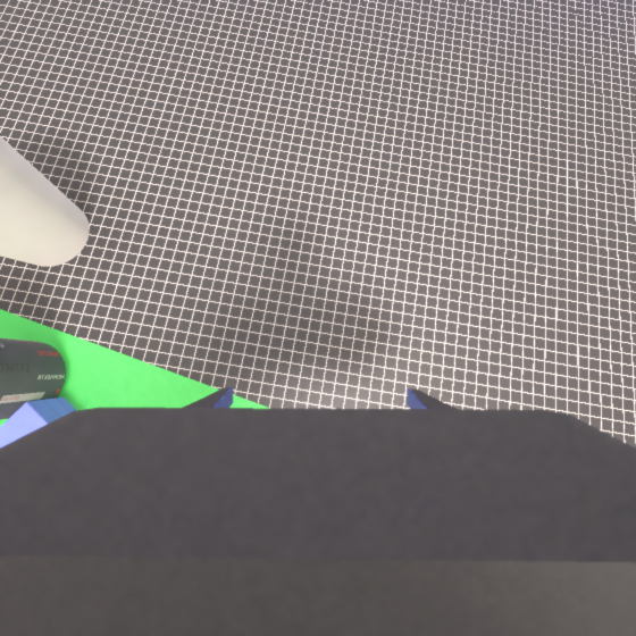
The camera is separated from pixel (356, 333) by 21.8 cm.
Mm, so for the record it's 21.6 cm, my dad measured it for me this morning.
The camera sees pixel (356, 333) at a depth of 21.6 cm.
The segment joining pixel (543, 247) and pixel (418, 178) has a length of 12.4 cm.
